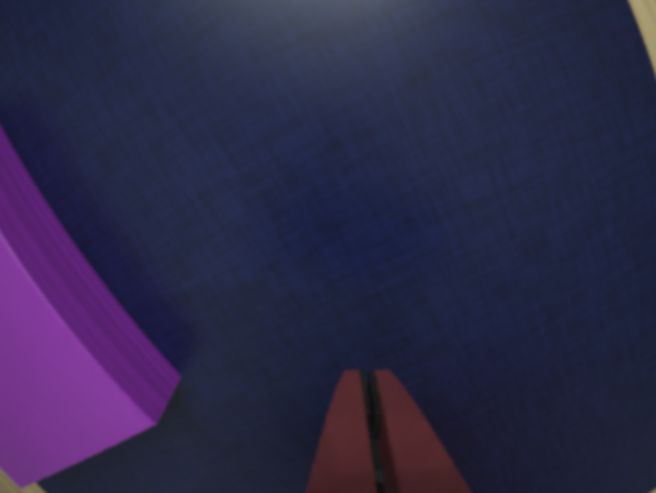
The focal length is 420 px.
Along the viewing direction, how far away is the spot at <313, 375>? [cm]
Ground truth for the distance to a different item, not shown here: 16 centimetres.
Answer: 14.2
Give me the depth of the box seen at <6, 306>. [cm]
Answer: 10.4
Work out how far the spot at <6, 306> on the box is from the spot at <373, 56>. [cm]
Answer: 13.4
